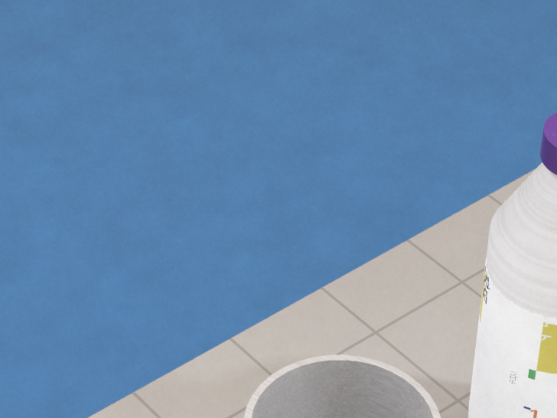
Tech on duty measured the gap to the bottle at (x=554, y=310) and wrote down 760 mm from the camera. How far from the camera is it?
760 mm
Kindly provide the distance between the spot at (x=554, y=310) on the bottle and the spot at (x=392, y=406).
about 83 mm
